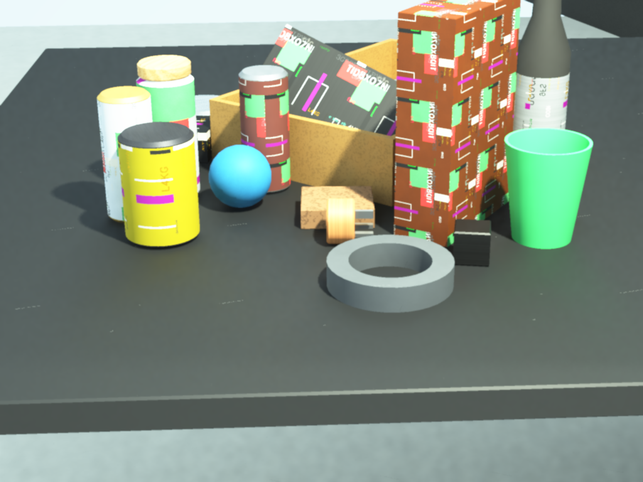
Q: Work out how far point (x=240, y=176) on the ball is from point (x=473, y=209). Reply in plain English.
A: It's about 24.1 centimeters.
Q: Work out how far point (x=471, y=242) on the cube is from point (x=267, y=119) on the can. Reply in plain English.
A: The distance is about 28.2 centimeters.
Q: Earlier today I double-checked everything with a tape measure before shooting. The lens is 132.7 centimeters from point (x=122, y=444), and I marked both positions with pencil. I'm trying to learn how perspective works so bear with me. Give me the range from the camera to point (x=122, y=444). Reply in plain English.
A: The depth is 132.7 centimeters.
